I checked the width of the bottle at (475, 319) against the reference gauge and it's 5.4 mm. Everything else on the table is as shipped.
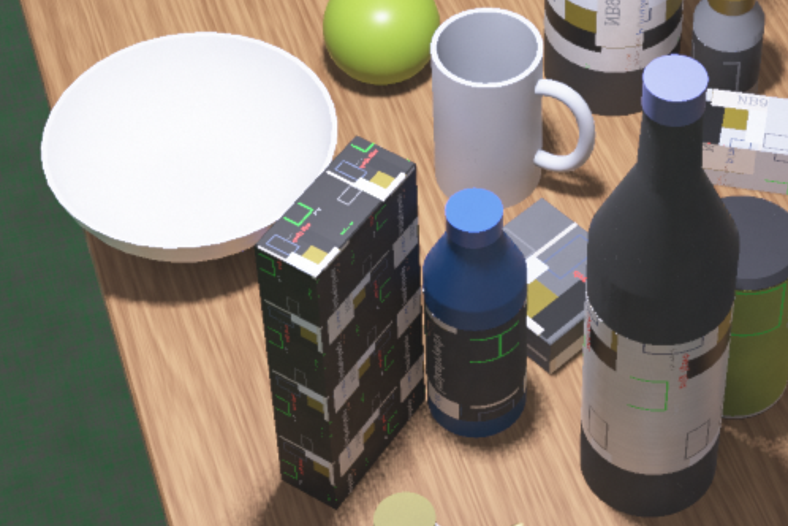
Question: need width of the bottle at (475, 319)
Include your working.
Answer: 5.4 mm can't be right, so I'll go by the picture.
Depth ≈ 121.1 cm
Edges: (424, 312), (526, 312)
Span in the image = 526 - 424 = 102 px
Focal length ≈ 2280 px
Actual span = depth × span in the image / focal length = 121.1 × 102 / 2280 = 5.4 cm
